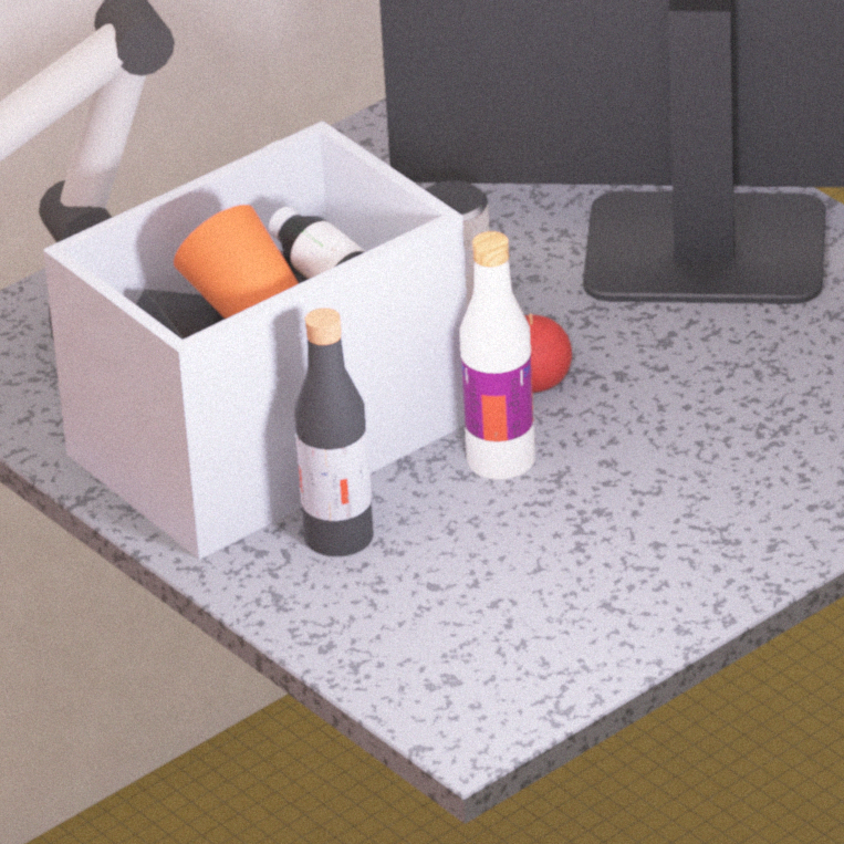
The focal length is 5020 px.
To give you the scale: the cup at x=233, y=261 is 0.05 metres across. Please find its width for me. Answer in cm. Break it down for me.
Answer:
True size = 5.0 cm (your figure)
So the width is 5.0 cm.
